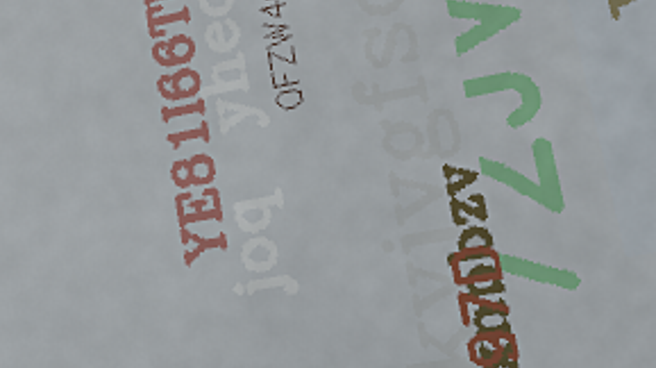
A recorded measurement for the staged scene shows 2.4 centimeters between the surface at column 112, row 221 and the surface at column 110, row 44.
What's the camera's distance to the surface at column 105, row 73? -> 11.9 centimeters
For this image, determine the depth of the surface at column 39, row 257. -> 11.7 centimeters
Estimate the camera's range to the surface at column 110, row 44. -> 12 centimeters
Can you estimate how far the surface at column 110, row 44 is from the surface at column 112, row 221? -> 2.4 centimeters
